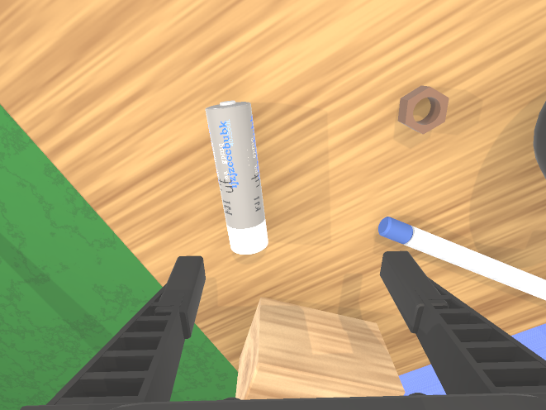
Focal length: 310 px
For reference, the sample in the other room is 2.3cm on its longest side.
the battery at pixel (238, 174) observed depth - 13cm
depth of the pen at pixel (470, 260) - 16cm
